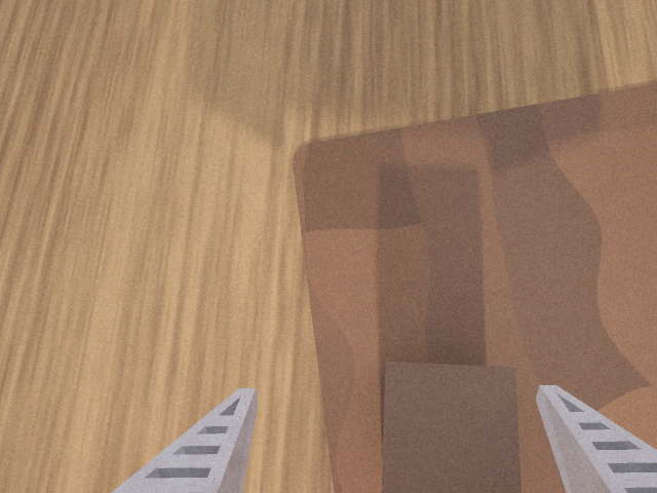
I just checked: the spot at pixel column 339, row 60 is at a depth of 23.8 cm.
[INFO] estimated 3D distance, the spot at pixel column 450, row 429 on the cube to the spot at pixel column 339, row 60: 19.4 cm
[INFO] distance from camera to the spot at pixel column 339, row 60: 23.8 cm
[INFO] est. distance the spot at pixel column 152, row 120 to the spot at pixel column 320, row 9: 11.4 cm
